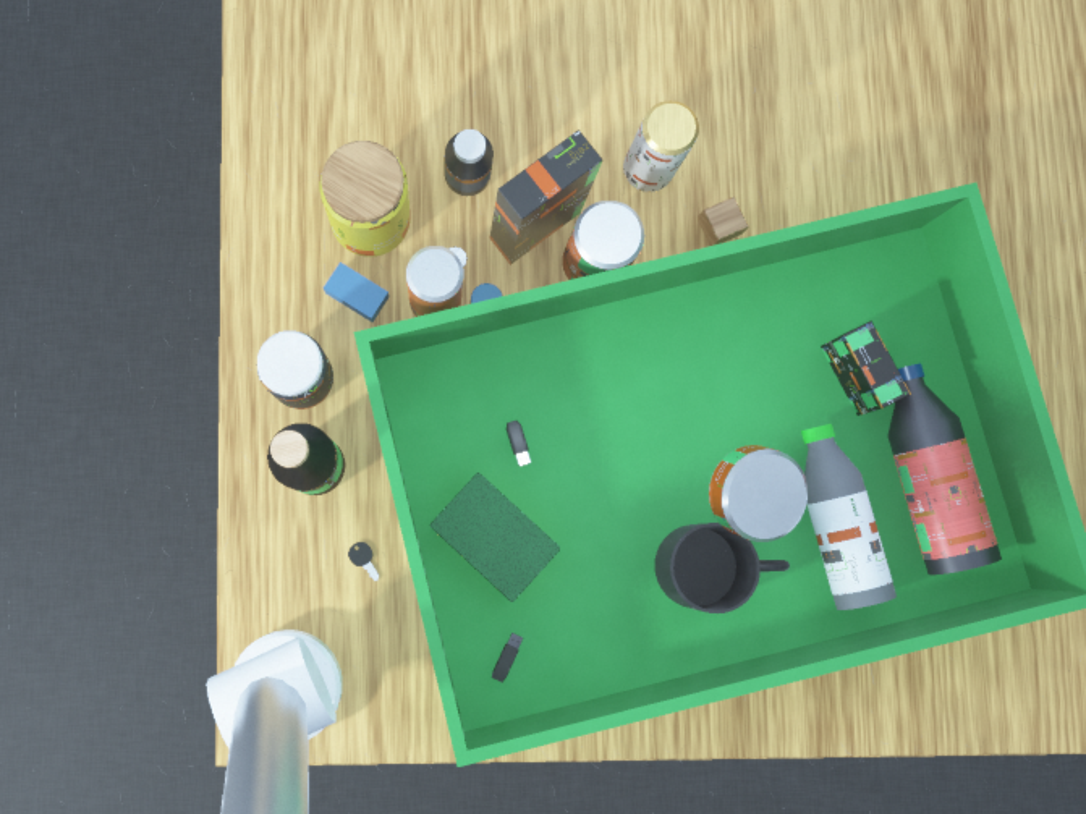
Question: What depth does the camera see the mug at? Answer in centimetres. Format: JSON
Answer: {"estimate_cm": 125.9}

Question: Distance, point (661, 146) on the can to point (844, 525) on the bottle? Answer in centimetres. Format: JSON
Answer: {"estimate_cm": 39.9}

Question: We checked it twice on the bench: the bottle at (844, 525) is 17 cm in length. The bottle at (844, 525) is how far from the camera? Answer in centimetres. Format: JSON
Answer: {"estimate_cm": 118.9}

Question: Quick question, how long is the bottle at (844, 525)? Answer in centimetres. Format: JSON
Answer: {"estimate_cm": 17}

